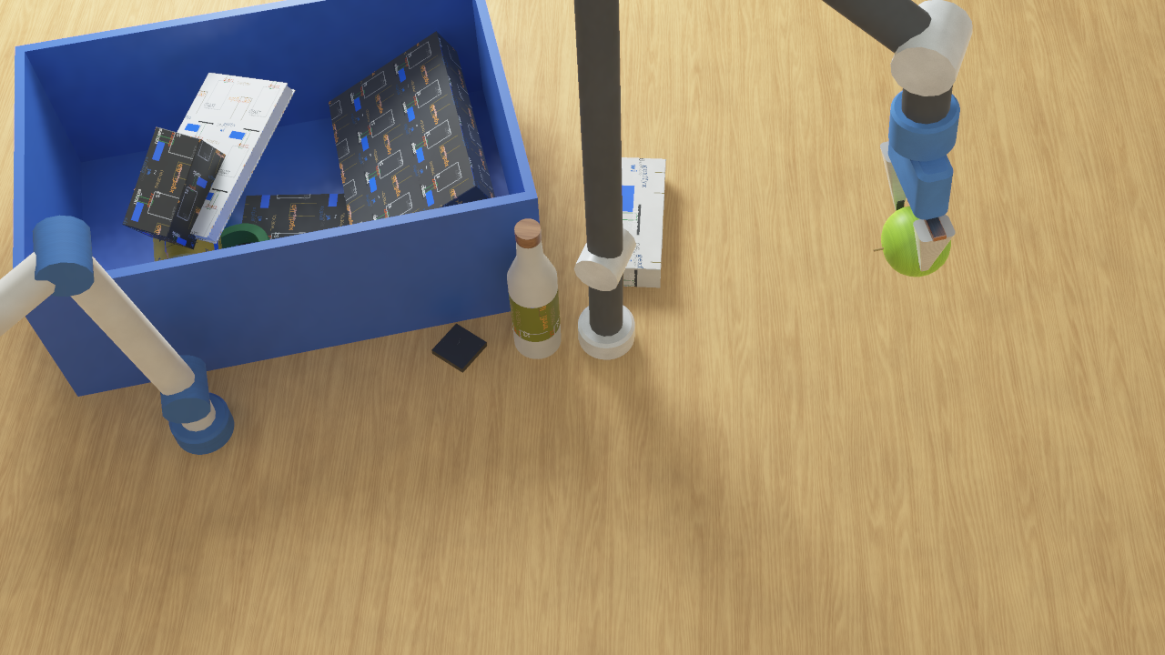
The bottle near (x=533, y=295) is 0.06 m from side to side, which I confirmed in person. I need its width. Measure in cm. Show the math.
True span ≈ 6.0 cm (as stated)
Answer: 6.0 cm
